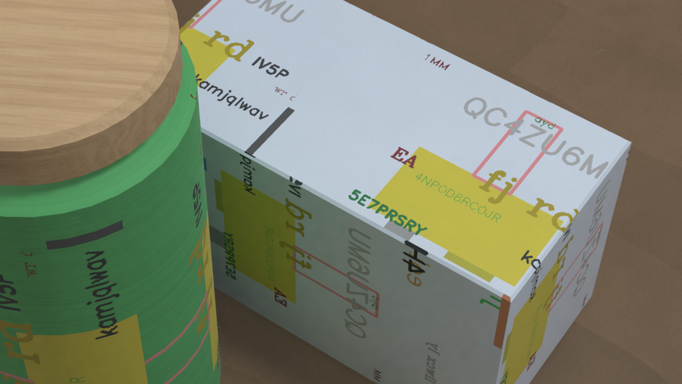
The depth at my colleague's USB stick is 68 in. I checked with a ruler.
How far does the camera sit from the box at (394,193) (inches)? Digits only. 15.1
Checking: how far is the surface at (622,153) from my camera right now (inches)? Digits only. 15.6
